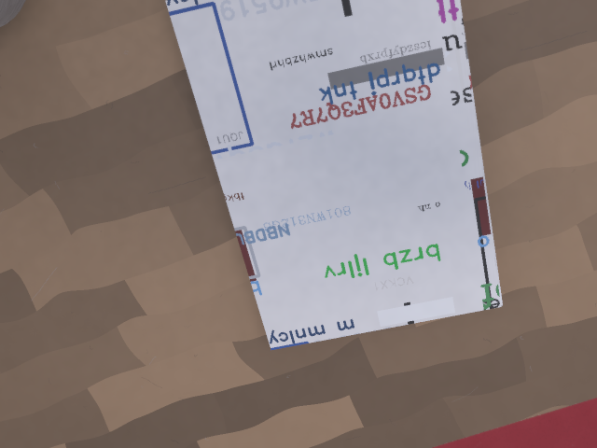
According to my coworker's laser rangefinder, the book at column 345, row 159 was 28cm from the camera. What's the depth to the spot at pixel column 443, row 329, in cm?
32.1
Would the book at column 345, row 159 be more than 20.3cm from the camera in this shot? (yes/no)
Yes
